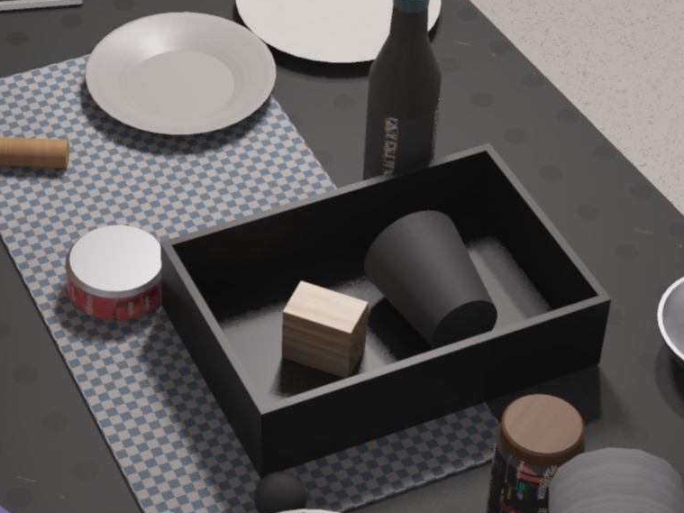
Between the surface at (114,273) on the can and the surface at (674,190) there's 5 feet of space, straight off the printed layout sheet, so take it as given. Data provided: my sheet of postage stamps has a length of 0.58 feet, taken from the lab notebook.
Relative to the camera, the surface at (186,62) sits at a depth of 7 feet.
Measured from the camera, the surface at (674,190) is 10 feet away.
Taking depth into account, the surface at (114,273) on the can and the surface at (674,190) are 5 feet apart.
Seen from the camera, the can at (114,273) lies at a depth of 6 feet.
